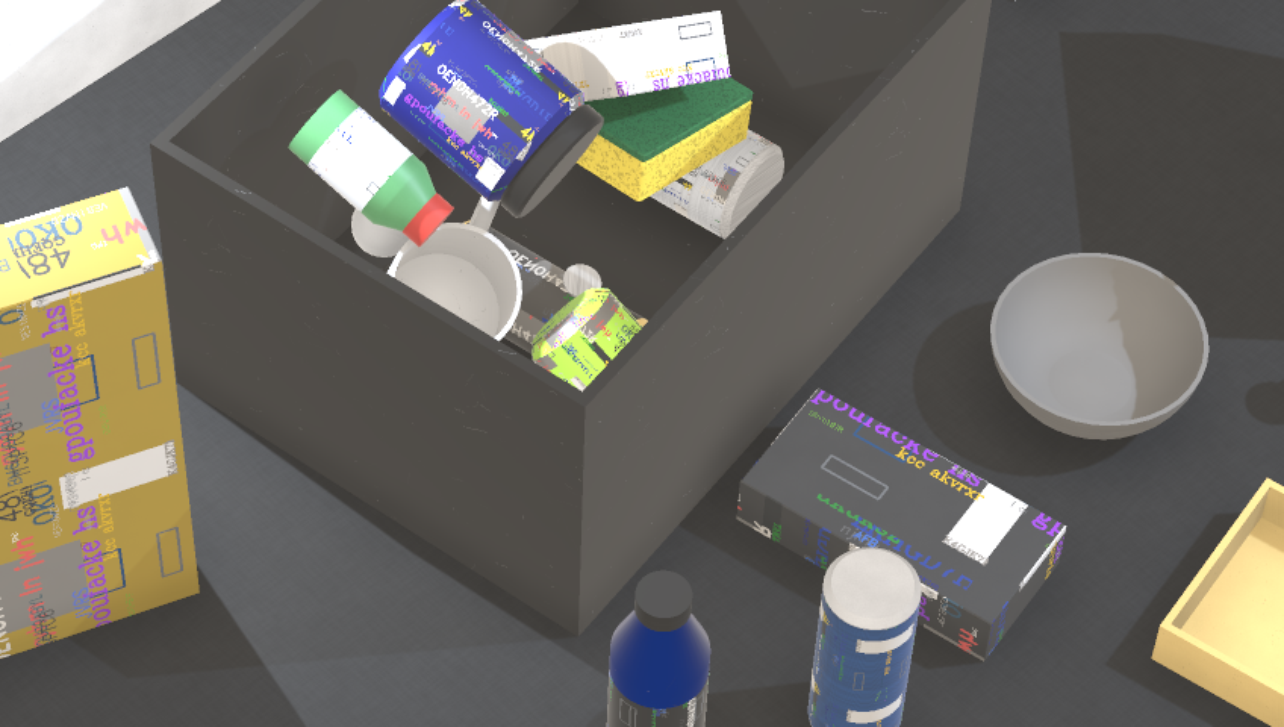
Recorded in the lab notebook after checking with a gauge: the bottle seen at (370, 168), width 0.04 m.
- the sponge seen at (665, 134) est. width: 0.05 m
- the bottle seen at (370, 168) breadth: 0.04 m
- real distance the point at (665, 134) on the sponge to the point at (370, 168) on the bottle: 0.18 m
